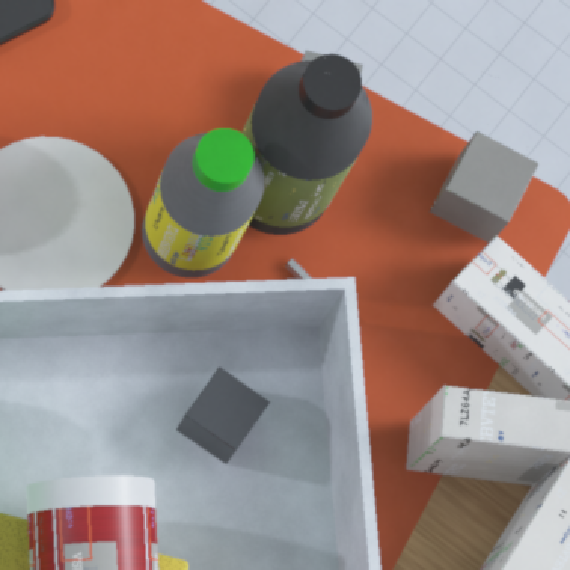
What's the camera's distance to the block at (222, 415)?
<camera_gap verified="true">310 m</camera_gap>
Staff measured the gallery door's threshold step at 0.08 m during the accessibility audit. It looks closer to 1.35 m, so I'd double-check that 310 m.
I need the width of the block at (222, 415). 0.03 m
